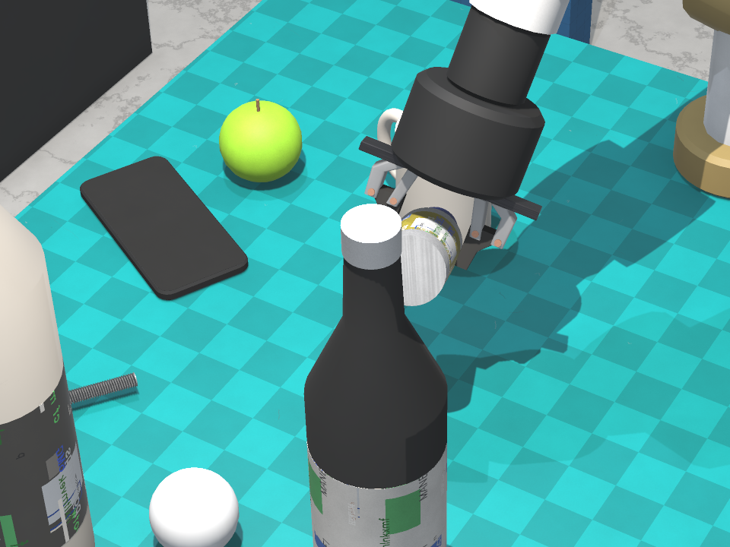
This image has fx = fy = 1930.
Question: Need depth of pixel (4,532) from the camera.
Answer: 1109mm.

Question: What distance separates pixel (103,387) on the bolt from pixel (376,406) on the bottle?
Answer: 335mm.

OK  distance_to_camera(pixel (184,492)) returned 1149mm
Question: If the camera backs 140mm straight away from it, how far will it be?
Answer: 1289mm.

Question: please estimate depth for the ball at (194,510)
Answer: 1145mm.

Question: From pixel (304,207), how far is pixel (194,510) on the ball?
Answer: 346mm.

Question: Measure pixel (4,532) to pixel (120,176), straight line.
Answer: 406mm.

